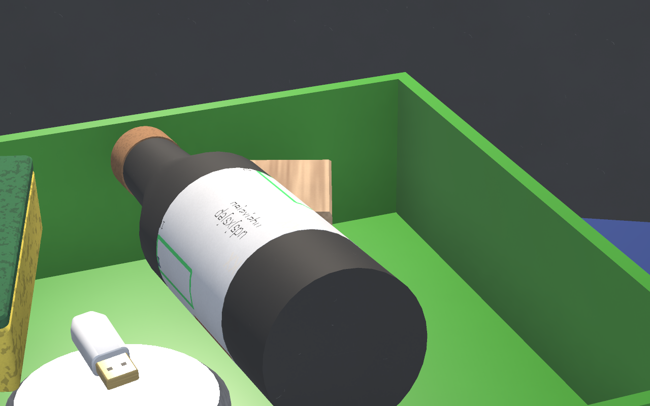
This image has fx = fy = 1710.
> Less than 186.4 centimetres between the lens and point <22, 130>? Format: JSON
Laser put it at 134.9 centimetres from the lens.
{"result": true}
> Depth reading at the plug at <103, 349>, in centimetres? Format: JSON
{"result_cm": 76}
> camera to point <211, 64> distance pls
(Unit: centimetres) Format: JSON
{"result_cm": 130}
